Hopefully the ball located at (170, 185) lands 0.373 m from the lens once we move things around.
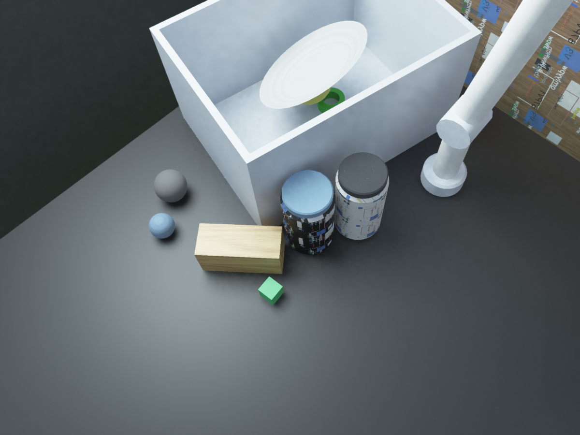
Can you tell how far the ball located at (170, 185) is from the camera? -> 0.866 m
